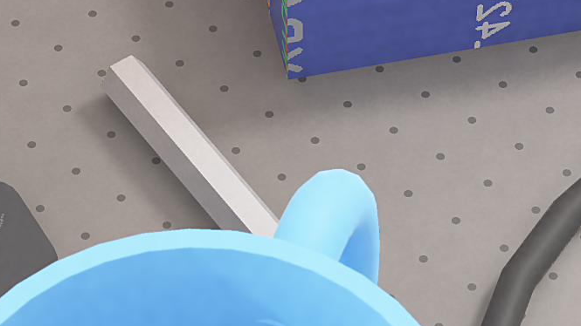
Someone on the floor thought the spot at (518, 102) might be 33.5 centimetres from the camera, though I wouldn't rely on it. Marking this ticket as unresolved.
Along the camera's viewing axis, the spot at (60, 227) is 50.6 centimetres out.
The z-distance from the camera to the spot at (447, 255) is 50.2 centimetres.
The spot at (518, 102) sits 52.3 centimetres from the camera.
